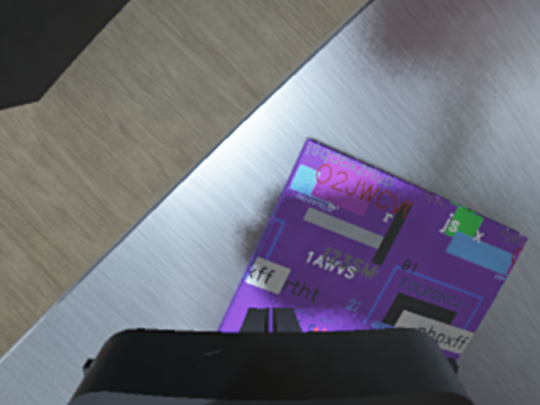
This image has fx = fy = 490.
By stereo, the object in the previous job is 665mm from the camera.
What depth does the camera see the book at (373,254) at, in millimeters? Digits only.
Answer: 298
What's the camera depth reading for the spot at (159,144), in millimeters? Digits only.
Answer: 1230
